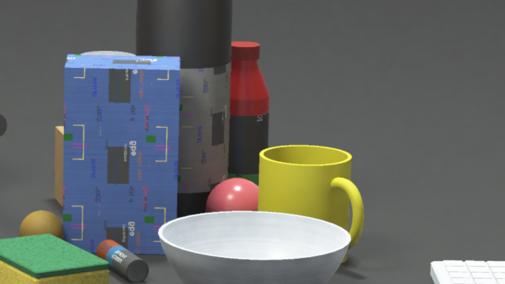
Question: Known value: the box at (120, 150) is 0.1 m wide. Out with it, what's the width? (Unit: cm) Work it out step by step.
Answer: Real span = 10.0 cm (your figure)
No estimate is needed, so the answer is 10.0 cm.
